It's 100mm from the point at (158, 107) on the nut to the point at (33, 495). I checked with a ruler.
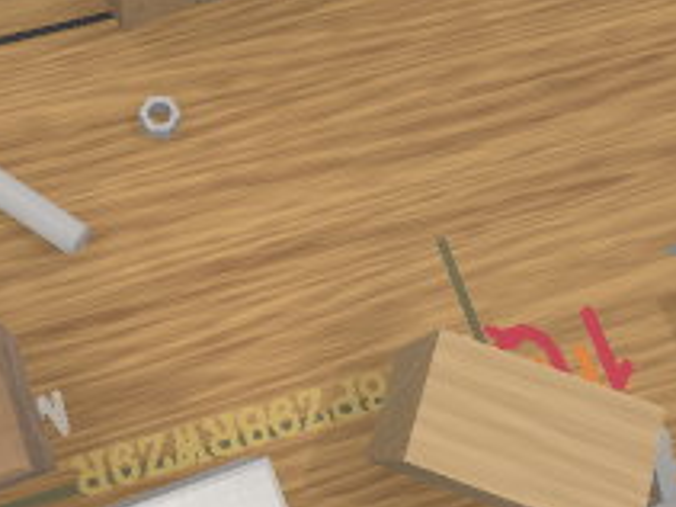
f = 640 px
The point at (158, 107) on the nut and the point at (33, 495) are 100mm apart.
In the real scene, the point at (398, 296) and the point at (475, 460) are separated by 46mm, point to point.
